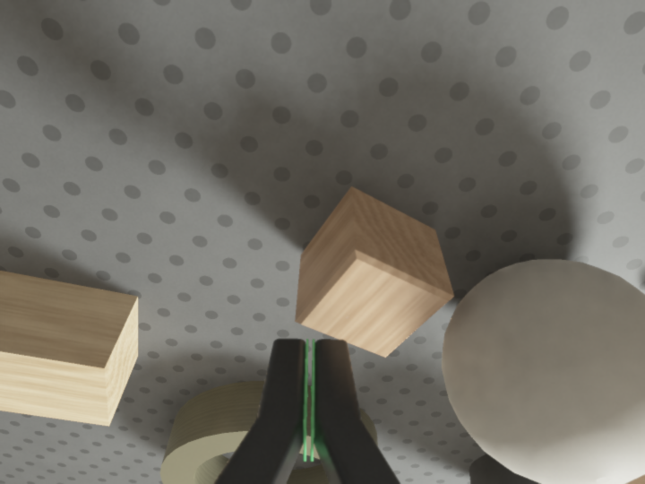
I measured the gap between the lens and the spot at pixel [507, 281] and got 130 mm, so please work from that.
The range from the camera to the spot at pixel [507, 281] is 130 mm.
